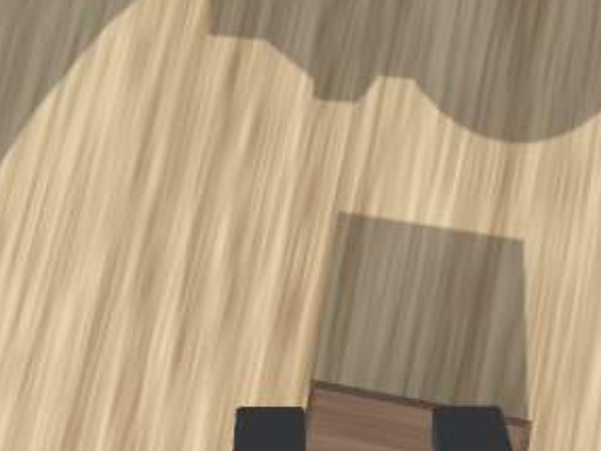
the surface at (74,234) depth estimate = 28 centimetres
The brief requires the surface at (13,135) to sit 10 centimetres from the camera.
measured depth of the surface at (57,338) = 28 centimetres
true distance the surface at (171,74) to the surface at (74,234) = 5 centimetres
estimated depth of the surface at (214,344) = 27 centimetres
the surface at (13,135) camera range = 29 centimetres
